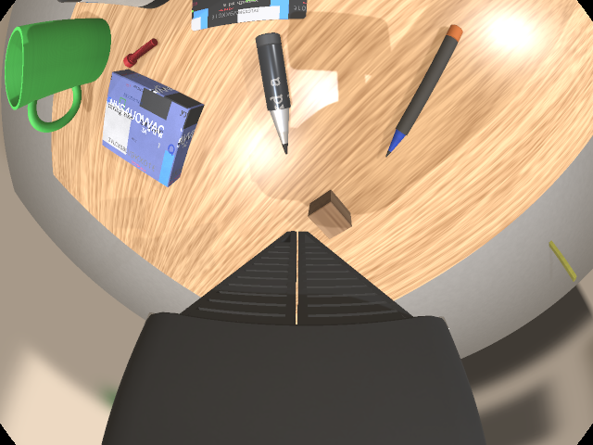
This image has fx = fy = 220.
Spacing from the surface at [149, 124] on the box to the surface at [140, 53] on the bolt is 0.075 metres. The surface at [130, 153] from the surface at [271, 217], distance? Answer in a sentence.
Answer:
From the surface at [130, 153] to the surface at [271, 217] it is 0.168 metres.
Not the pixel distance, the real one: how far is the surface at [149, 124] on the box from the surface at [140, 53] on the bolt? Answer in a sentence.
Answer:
The surface at [149, 124] on the box and the surface at [140, 53] on the bolt are 0.075 metres apart.
